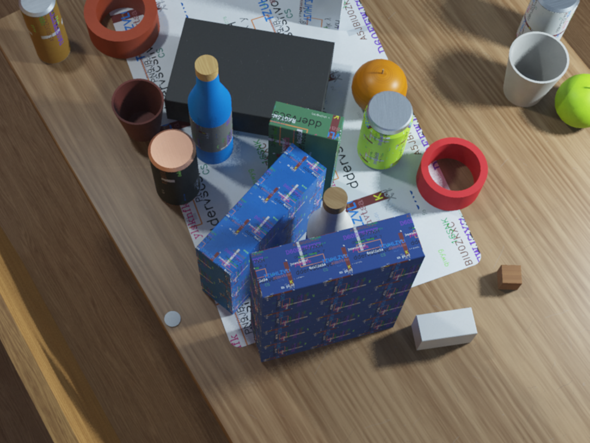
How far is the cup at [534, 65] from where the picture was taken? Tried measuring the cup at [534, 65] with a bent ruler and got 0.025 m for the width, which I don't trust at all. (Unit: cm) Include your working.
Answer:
Real size: about 11.0 cm
Endpoints: (505, 94), (556, 38)
Apparent size = sqrt((556 - 505)^2 + (94 - 38)^2) = 76 px
Focal length: about 990 px
Depth = focal length * real size / apparent size = 990 * 11.0 / 76 = 143.3 cm
